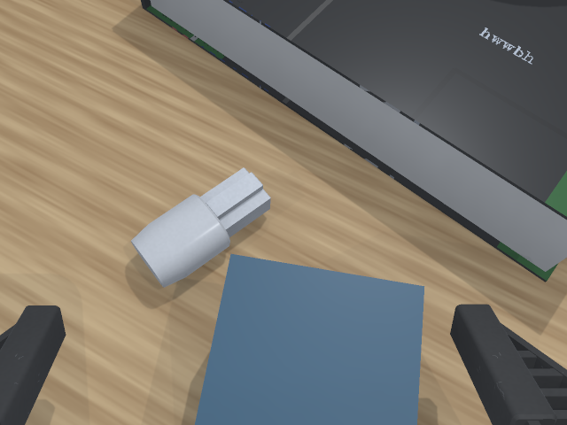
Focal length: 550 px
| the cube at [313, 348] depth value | 10.1 centimetres. |
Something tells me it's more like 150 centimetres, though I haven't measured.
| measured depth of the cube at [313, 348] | 10.1 centimetres. |
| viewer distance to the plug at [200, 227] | 13.6 centimetres. |
